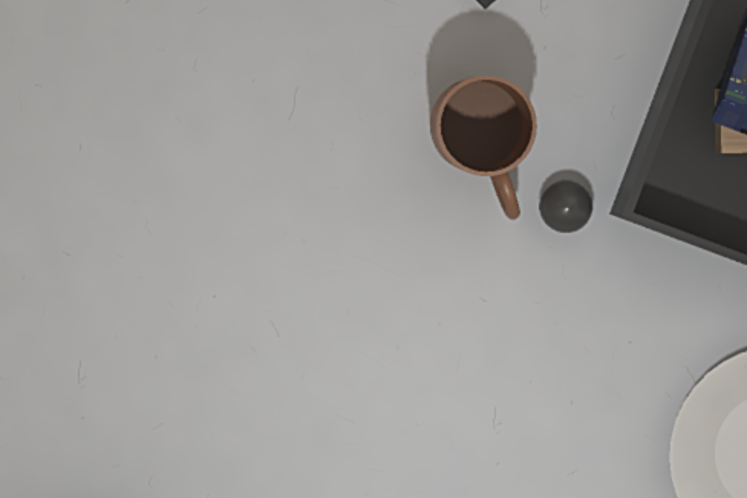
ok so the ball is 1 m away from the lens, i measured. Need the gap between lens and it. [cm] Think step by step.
Distance ≈ 100.0 cm, as given
No estimate is needed, so the answer is 100.0 cm.
